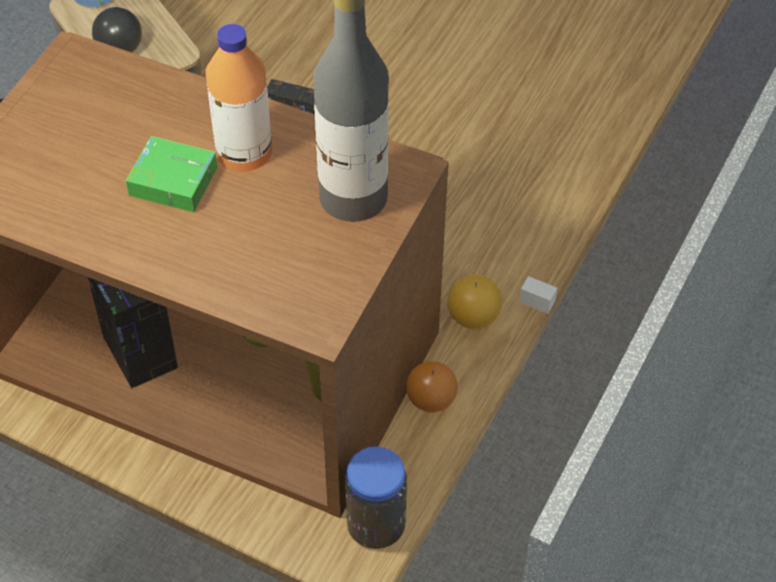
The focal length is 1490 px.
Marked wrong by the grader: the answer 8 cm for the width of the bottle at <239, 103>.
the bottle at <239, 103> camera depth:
158 cm
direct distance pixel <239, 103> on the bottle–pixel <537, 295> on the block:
55 cm
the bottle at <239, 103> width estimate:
6 cm
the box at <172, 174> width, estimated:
8 cm
